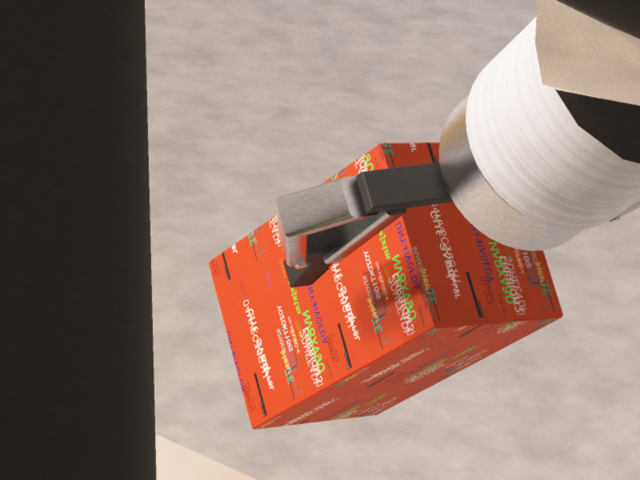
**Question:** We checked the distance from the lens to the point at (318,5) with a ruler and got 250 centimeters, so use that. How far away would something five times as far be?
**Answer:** It works out to 1250 centimeters.

